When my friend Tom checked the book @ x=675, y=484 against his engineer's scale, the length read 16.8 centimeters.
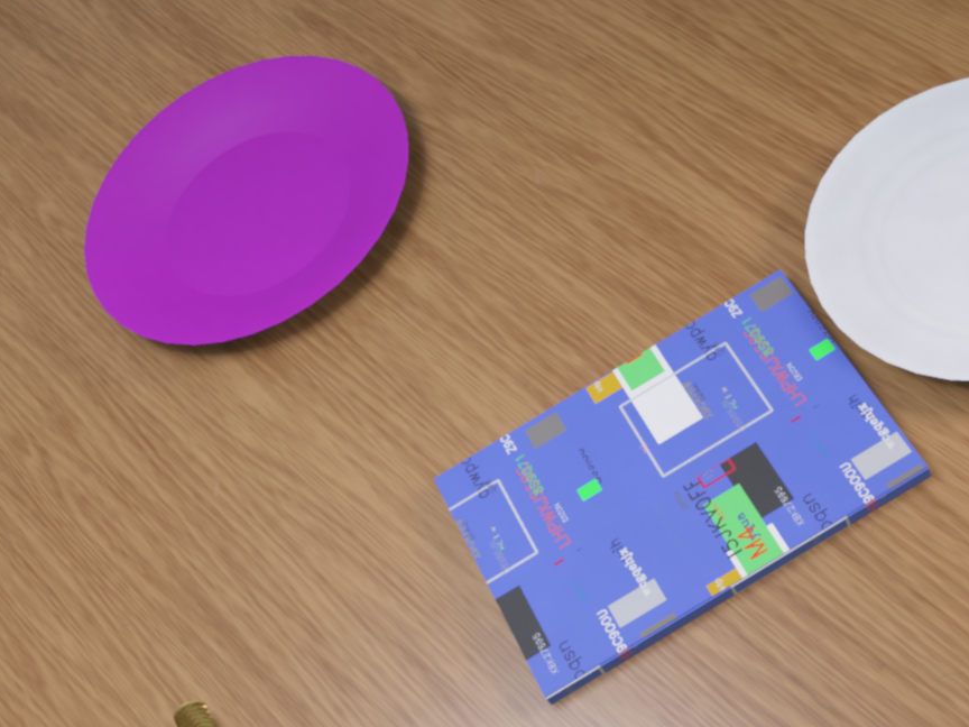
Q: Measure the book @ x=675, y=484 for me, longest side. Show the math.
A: True size = 16.8 cm (from the question)
There's nothing to calculate: the length is 16.8 cm.
